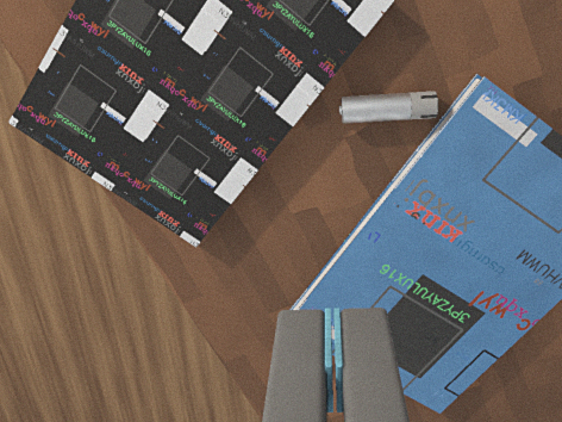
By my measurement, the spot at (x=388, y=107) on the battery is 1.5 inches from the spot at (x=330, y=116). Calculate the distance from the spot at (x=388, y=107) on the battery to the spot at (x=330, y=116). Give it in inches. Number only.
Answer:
1.5
